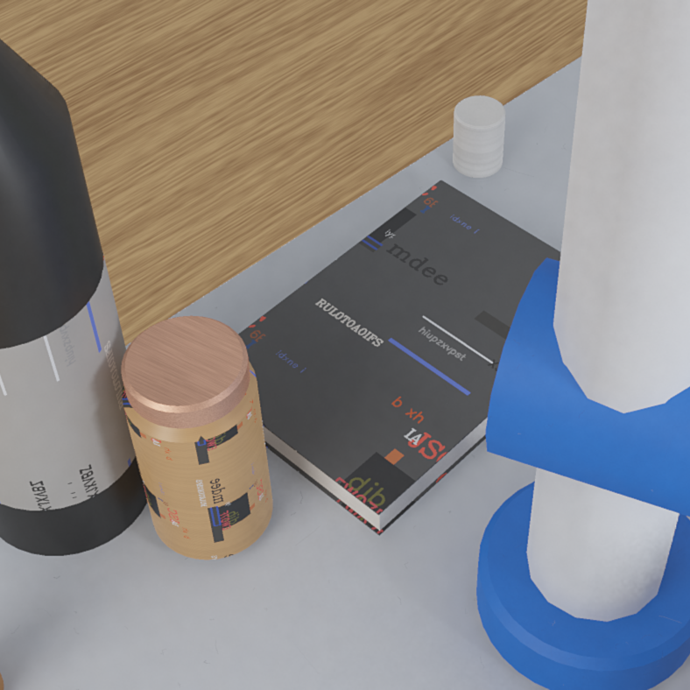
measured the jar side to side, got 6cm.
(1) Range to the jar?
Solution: 63.1cm.
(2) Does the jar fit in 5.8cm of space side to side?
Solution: No.
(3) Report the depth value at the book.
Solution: 77.5cm.
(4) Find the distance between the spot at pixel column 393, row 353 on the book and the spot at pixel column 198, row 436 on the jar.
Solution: 17.4cm.
